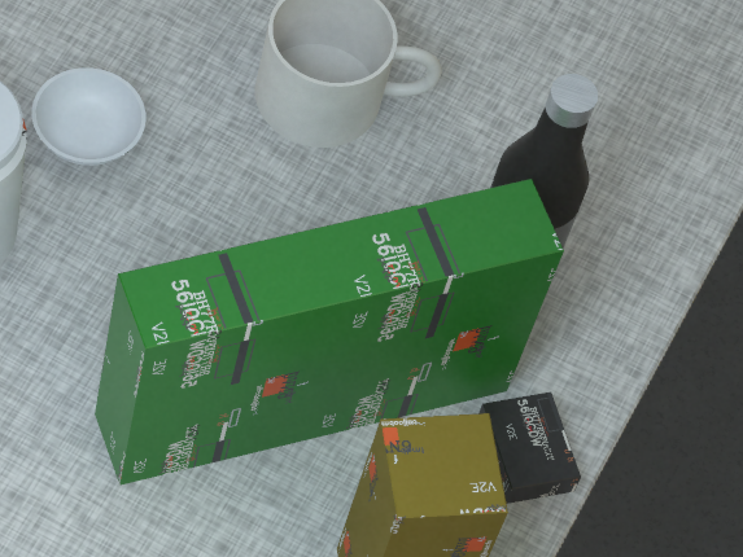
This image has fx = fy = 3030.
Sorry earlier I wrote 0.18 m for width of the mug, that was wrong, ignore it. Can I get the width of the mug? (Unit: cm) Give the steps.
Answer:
Distance ≈ 215.1 cm
Edge pixels: (271, 127), (388, 11)
Apparent size = √((388 − 271)² + (127 − 11)²) = 165 px
Actual size = distance × apparent size ÷ focal length = 215.1 × 165 ÷ 3030 = 11.7 cm
